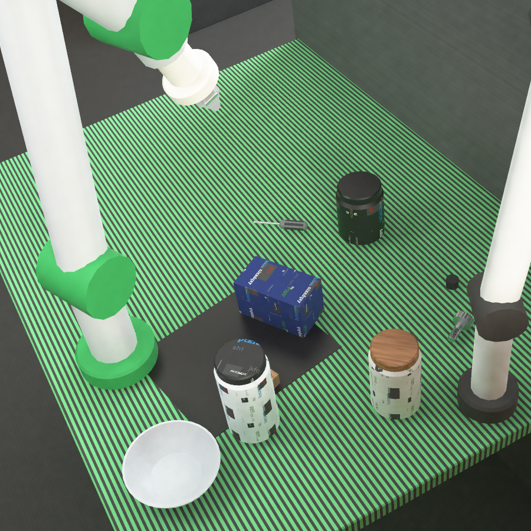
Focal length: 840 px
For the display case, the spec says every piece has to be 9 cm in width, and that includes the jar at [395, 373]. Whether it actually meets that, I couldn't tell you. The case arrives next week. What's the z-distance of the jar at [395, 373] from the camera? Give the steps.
Actual span ≈ 6.6 cm
Edges: (369, 374), (420, 374)
Span in pixels = 420 − 369 = 51 px
Depth = focal length × actual span ÷ span in pixels = 840 × 6.6 ÷ 51 = 108.7 cm
